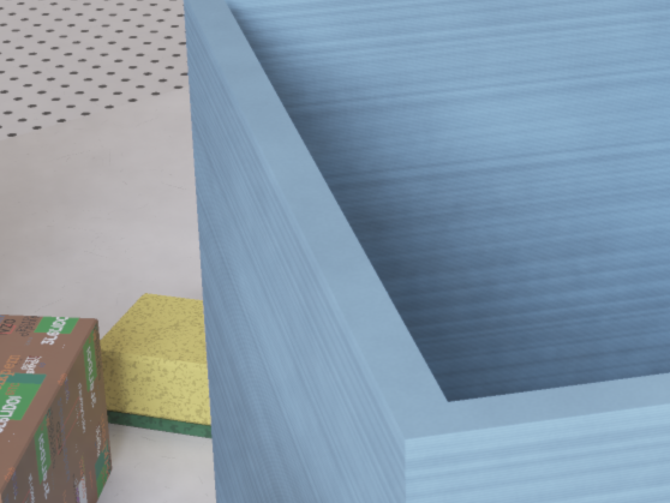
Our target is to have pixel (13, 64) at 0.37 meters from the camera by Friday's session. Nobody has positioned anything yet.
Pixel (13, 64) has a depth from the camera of 3.87 meters.
